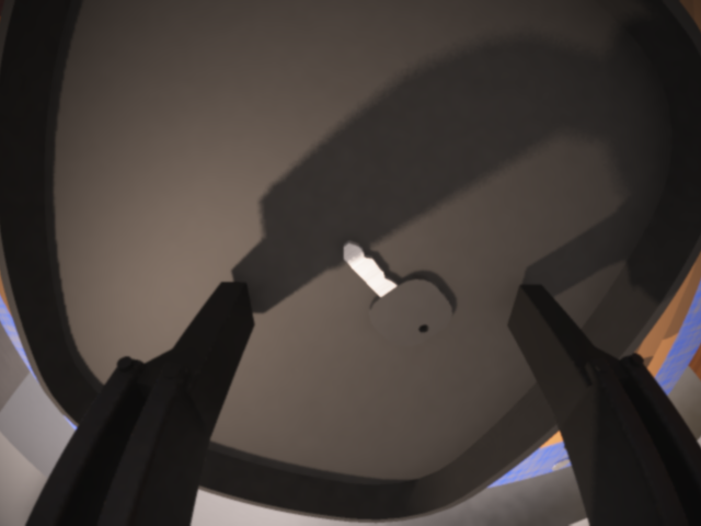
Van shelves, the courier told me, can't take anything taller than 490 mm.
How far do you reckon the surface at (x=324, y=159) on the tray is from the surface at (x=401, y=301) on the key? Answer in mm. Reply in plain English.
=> The 3D distance between the surface at (x=324, y=159) on the tray and the surface at (x=401, y=301) on the key comes to 54 mm.
